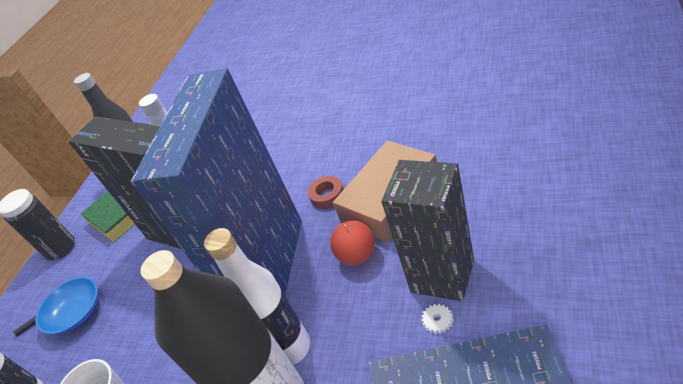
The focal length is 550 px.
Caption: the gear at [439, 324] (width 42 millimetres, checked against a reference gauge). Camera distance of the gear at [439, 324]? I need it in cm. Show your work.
Actual size ~ 4.2 cm (as stated)
Endpoints: (423, 324), (451, 313)
Size in pixels = sqrt((451 - 423)**2 + (324 - 313)**2) = 30 px
Distance from the camera = focal length * actual size / size in pixels = 550 * 4.2 / 30 = 77.0 cm
